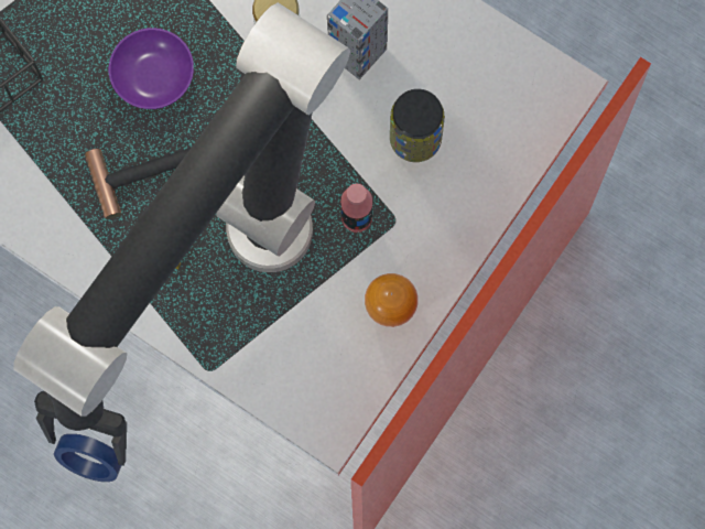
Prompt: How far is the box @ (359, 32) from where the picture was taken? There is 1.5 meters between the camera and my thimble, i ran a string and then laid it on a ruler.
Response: 3.07 meters

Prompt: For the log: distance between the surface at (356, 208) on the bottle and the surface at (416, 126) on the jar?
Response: 0.16 meters

